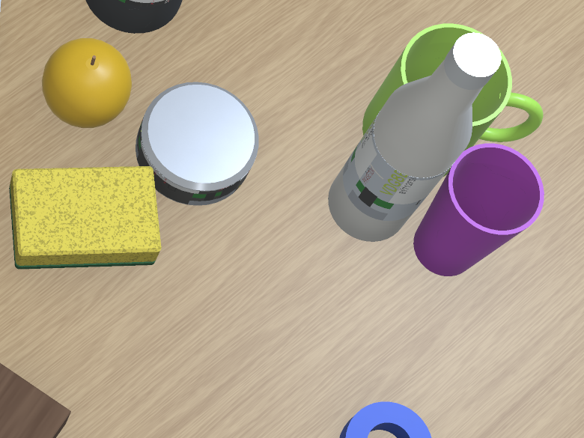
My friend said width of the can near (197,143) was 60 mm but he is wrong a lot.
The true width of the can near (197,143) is 84 mm.
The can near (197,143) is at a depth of 1184 mm.
